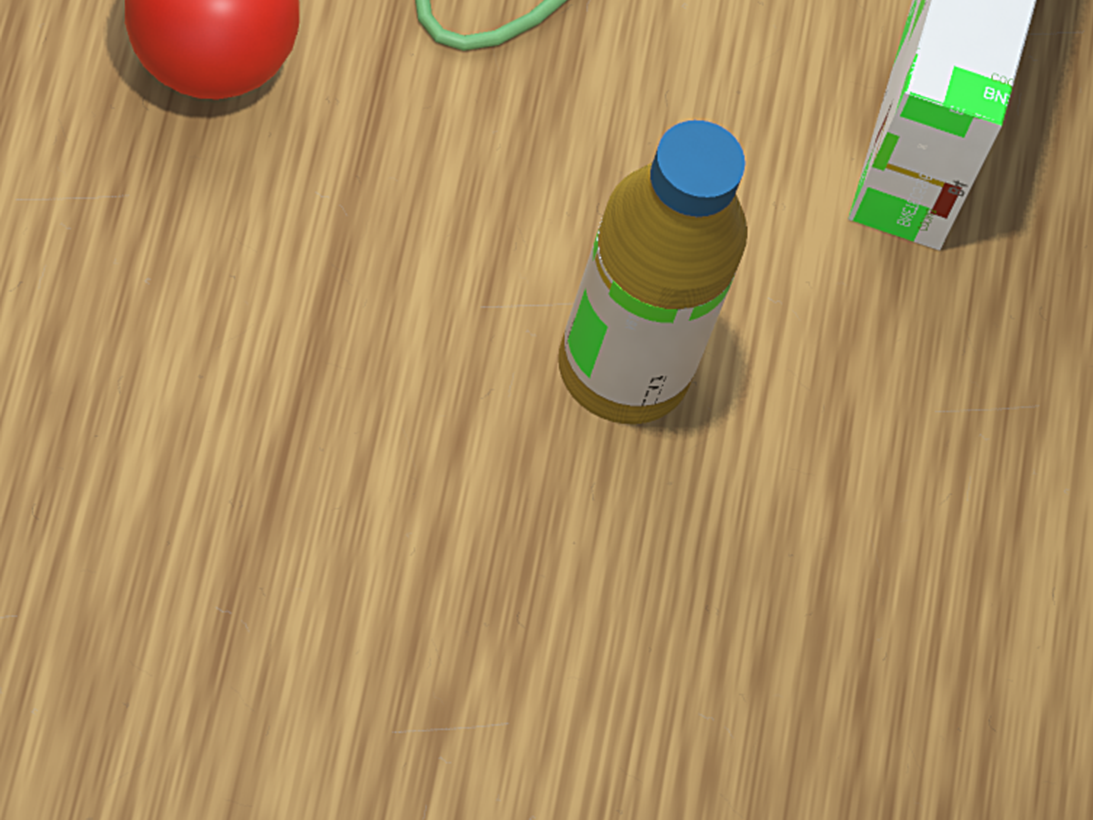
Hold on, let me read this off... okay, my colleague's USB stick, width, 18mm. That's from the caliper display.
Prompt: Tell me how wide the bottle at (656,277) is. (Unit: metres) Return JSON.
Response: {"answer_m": 0.05}

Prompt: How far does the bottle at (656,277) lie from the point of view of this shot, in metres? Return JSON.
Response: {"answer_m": 1.26}

